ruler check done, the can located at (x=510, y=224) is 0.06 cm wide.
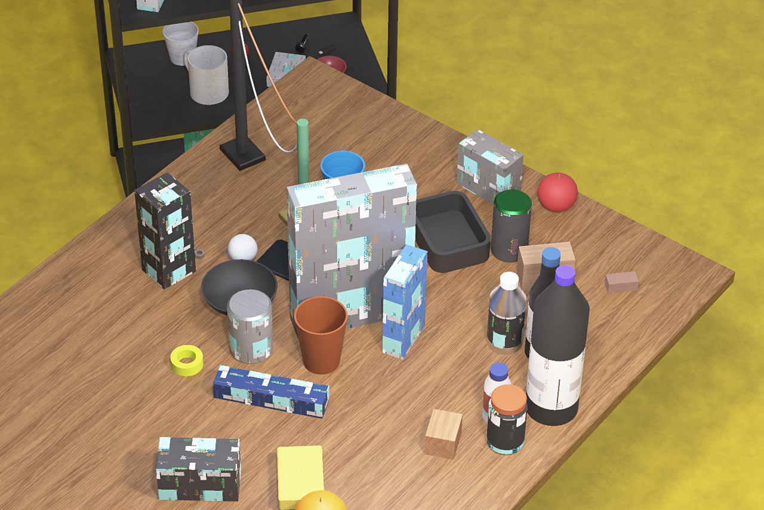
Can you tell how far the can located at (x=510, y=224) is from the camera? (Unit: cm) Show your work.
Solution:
0.06 cm can't be right, so I'll go by the picture.
Real span: about 6.5 cm
Endpoints: (492, 224), (529, 227)
Span in the image = sqrt((529 - 492)^2 + (227 - 224)^2) = 37 px
Focal length: about 2070 px
Depth = focal length * real span / span in the image = 2070 * 6.5 / 37 = 363.6 cm
